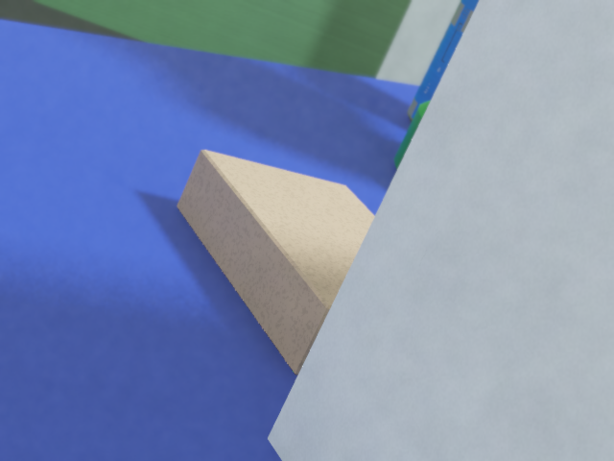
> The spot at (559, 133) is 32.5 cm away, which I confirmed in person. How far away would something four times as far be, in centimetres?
130
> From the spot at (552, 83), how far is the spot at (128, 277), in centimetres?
19.9
